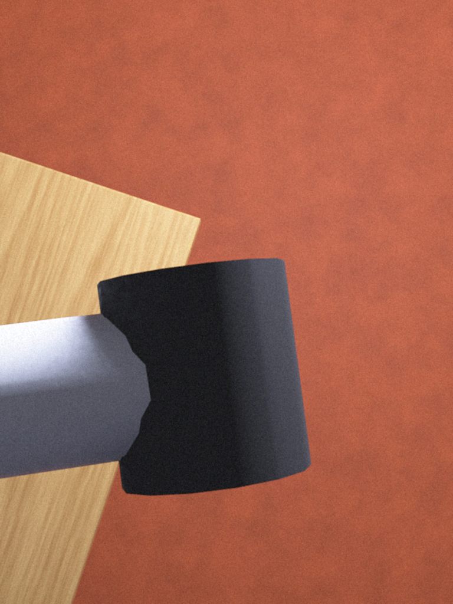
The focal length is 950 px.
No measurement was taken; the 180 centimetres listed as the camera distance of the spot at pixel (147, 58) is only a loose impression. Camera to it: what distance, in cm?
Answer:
It's 188 centimetres away.
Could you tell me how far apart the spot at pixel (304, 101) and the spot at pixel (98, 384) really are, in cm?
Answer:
They're about 162 centimetres apart.
